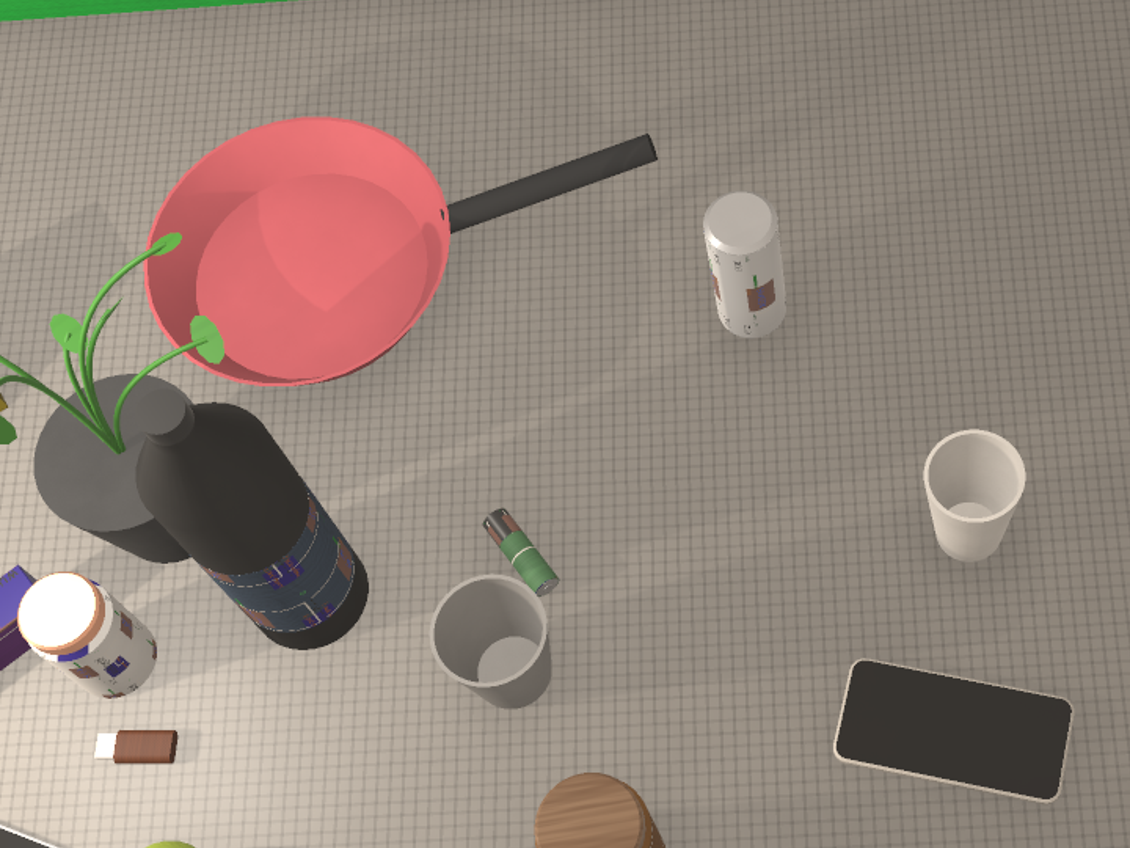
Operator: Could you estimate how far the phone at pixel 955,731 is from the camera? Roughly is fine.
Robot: ~52 inches
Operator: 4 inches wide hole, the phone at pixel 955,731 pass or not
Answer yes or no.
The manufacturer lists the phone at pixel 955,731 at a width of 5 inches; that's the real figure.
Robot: No
